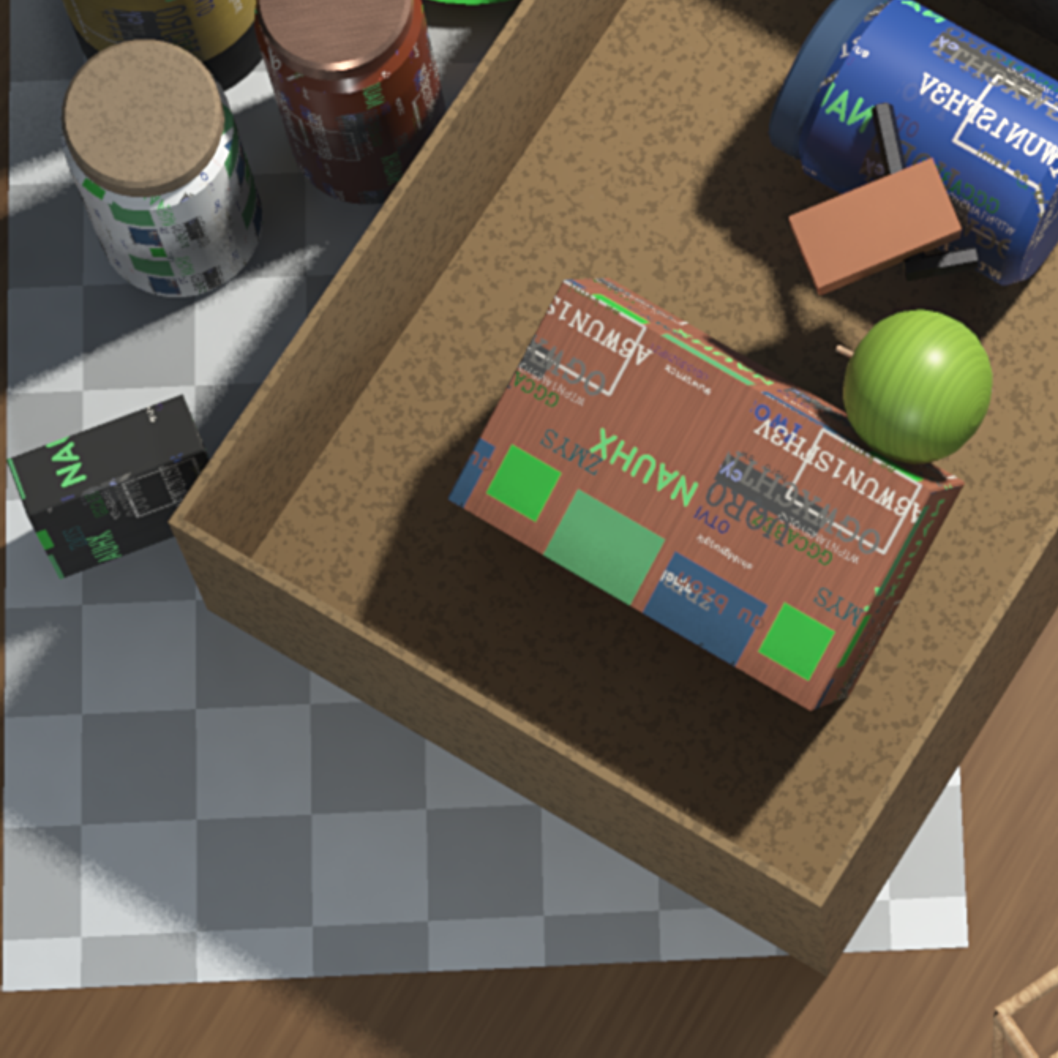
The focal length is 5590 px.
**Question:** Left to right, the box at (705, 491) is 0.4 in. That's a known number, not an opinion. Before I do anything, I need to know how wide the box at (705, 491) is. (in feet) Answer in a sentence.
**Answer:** About 0.4 ft, going by the photo. Is 0.4 in a typo?

